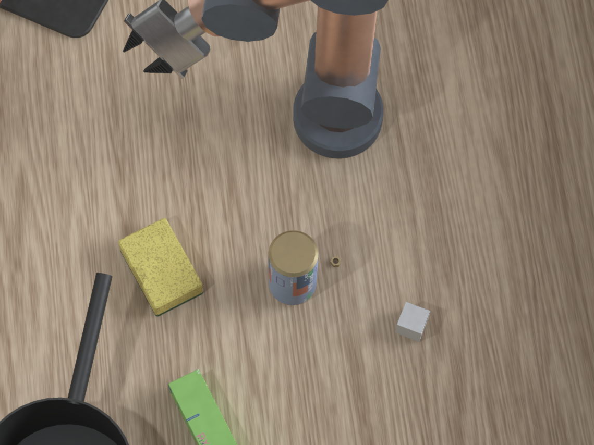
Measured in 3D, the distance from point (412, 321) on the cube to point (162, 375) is 0.35 meters.
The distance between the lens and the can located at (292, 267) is 2.21 meters.
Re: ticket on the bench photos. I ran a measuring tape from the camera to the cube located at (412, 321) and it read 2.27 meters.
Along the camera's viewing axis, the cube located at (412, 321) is 2.27 meters out.
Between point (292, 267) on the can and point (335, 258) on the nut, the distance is 0.14 meters.
